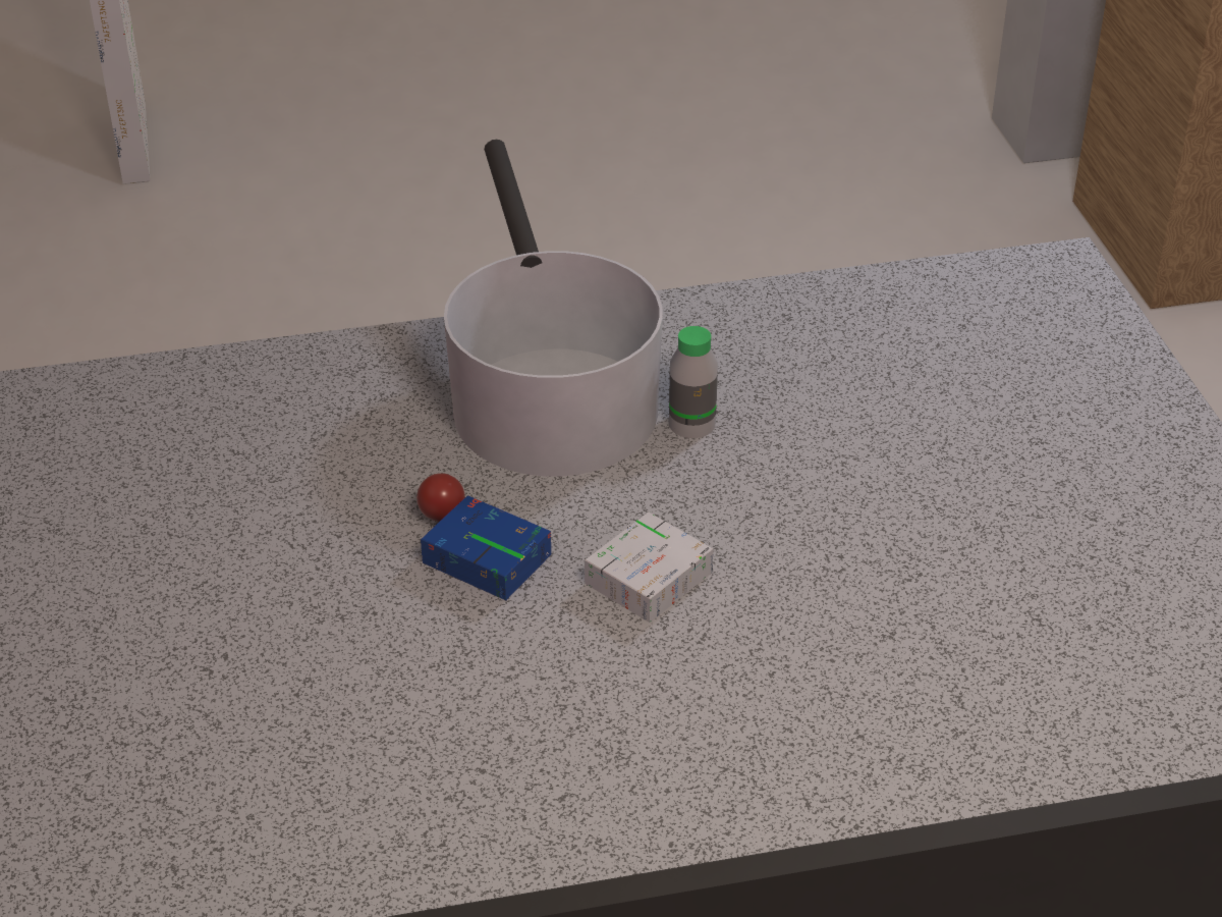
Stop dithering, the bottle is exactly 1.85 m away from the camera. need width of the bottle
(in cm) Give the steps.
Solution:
Depth = 185.0 cm (given)
Edge pixels: (669, 382), (716, 382)
Span in pixels = 716 - 669 = 47 px
Focal length ≈ 2010 px
Real span = depth × span in pixels / focal length = 185.0 × 47 / 2010 = 4.3 cm
